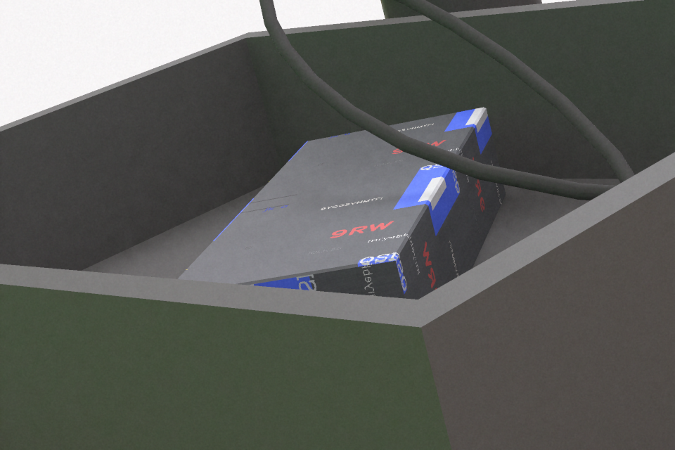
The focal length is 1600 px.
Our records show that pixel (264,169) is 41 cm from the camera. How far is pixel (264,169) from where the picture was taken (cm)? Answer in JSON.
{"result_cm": 41}
